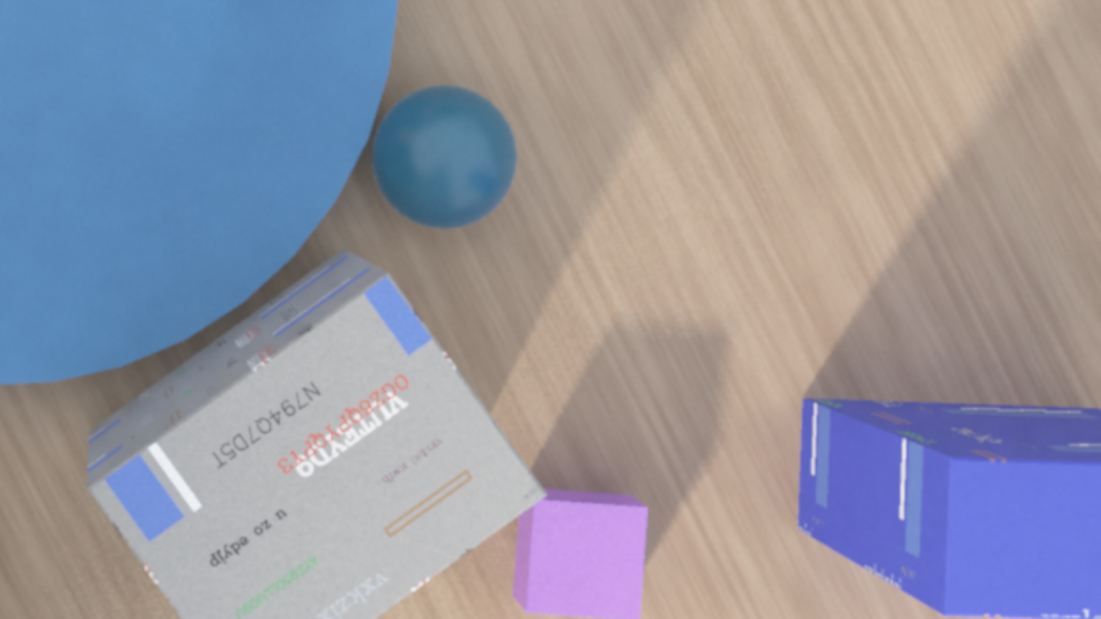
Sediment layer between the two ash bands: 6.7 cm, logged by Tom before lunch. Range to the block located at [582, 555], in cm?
roughly 100.6 cm
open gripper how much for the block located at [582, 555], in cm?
roughly 3.7 cm
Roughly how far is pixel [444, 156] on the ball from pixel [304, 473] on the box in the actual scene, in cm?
roughly 15.1 cm
